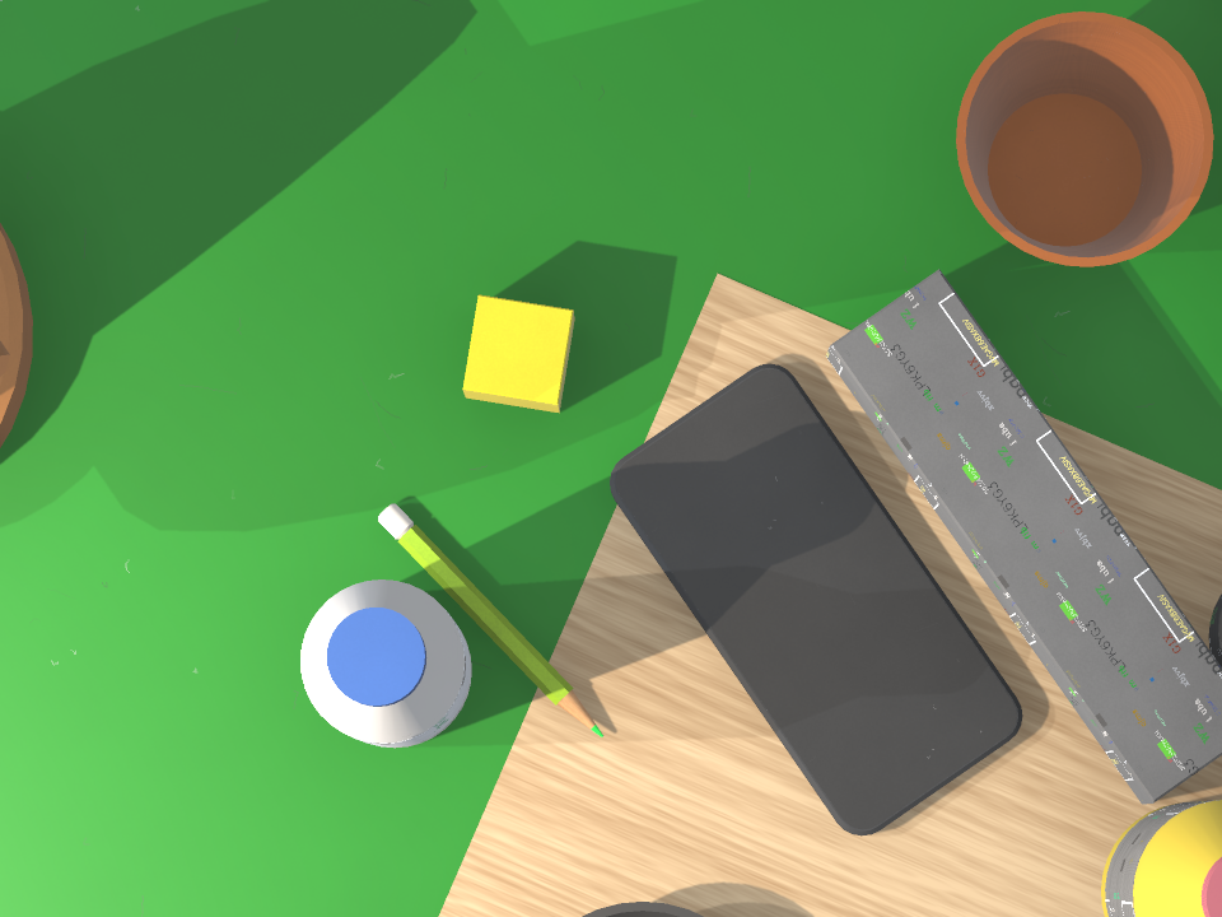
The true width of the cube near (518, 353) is 0.03 m.
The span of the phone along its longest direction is 0.15 m.
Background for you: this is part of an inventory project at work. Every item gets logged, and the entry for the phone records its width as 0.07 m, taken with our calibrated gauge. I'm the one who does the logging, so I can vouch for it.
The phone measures 0.07 m across.
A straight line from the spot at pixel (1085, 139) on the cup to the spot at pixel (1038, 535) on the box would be 0.14 m long.
